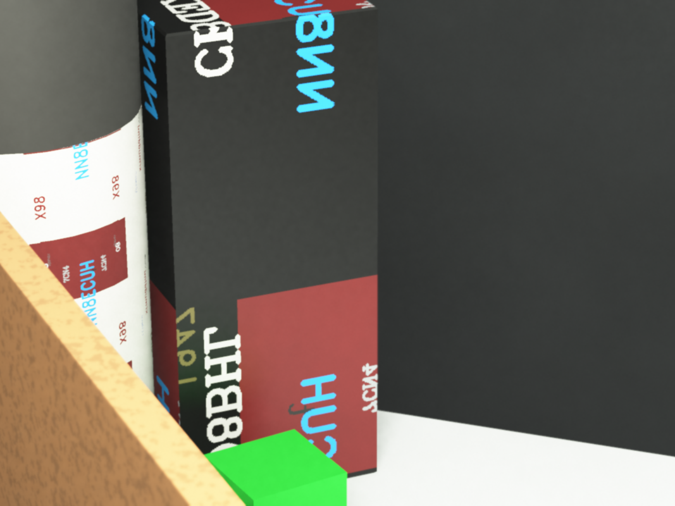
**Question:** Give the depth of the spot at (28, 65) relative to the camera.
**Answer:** 0.697 metres

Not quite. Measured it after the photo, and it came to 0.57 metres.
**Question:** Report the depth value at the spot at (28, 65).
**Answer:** 0.57 metres

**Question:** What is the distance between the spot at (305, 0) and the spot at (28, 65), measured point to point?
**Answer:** 0.093 metres

